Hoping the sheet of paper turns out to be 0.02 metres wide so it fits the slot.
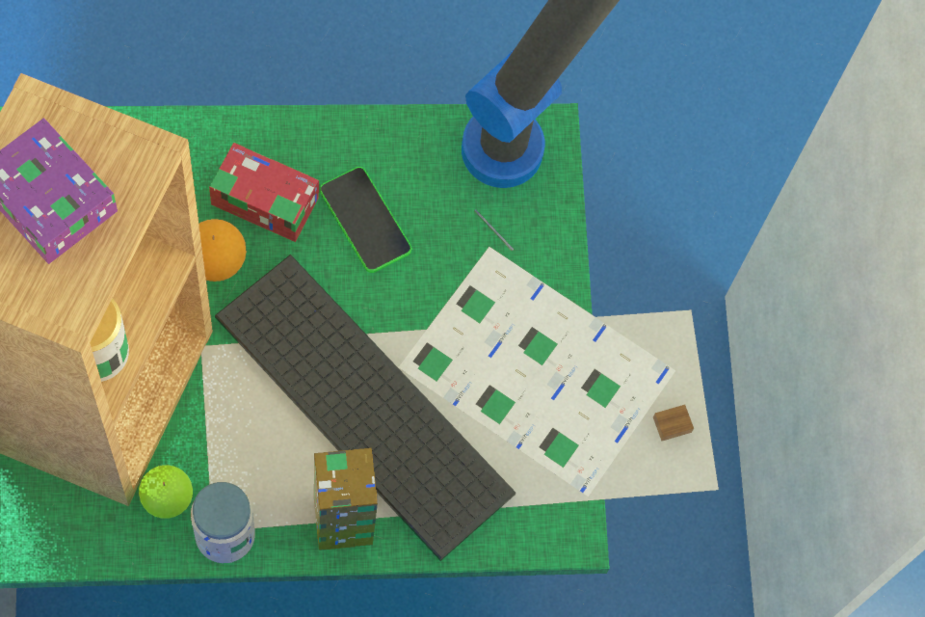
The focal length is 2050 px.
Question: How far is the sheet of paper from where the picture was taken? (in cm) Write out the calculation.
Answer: True size ≈ 20.9 cm
Edges: (493, 432), (579, 306)
Size in pixels = √((579 - 493)² + (432 - 306)²) = 153 px
Depth = focal length × true size / size in pixels = 2050 × 20.9 / 153 = 280.0 cm
